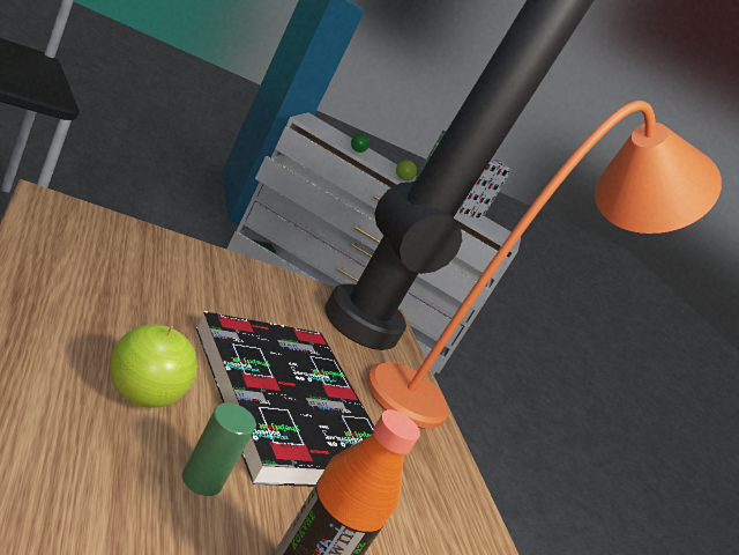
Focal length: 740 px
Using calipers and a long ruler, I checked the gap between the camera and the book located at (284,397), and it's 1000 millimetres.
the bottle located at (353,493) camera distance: 664 millimetres
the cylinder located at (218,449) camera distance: 793 millimetres
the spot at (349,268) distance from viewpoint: 3471 millimetres
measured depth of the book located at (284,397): 1000 millimetres
